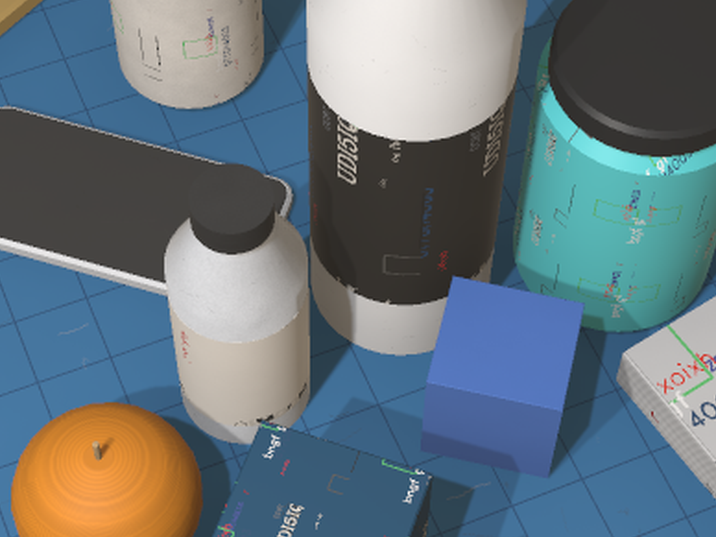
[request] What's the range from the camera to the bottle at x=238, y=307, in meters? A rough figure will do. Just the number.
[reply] 0.68
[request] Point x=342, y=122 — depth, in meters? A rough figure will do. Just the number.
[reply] 0.67
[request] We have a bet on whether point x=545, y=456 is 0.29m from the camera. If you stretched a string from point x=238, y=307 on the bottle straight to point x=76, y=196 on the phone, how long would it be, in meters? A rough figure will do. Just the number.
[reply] 0.16
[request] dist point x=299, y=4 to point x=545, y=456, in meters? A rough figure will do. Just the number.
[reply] 0.26
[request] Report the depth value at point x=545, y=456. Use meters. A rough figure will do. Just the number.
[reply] 0.74
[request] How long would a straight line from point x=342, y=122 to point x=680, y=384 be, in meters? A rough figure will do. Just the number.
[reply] 0.19
